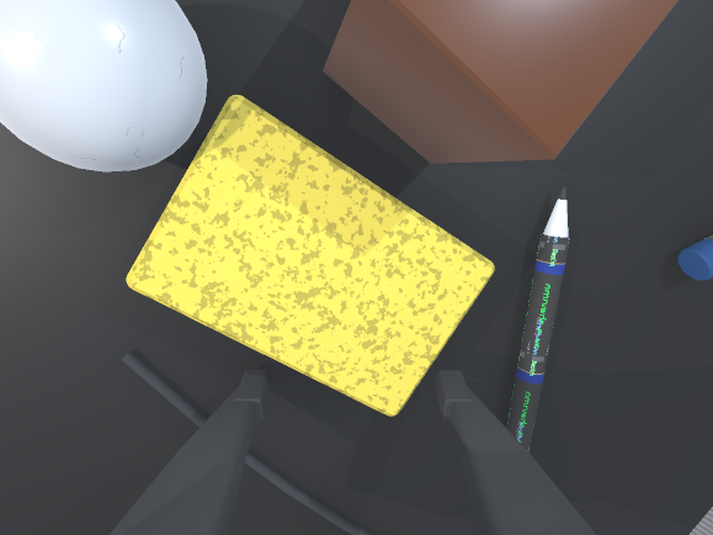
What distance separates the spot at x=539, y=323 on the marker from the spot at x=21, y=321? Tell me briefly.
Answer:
Straight line: 0.213 m.
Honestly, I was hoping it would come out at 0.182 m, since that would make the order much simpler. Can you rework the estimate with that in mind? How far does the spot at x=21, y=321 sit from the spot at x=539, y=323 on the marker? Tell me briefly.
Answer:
Around 0.213 m.
